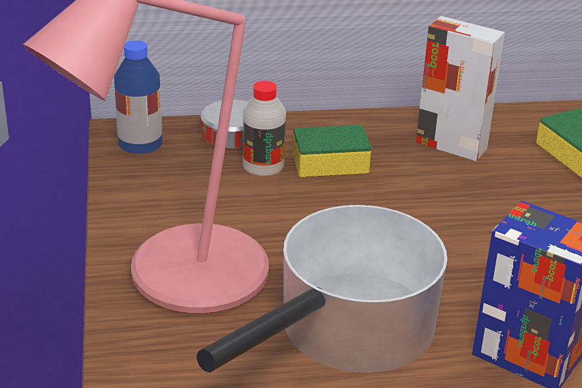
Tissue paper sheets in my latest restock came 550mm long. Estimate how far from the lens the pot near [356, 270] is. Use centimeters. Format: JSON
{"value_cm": 127.6}
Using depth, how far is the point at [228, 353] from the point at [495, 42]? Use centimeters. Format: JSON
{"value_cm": 62.1}
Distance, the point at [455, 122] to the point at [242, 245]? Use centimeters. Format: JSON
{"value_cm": 37.1}
